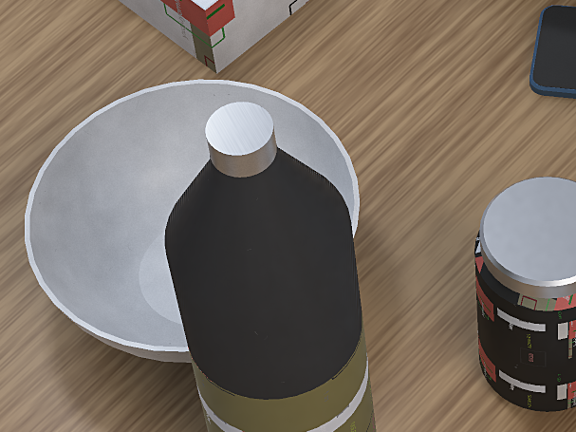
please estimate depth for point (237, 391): 1057 mm.
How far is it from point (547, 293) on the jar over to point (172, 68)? Somewhere around 366 mm.
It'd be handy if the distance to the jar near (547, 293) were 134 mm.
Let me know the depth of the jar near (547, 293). 1120 mm from the camera.
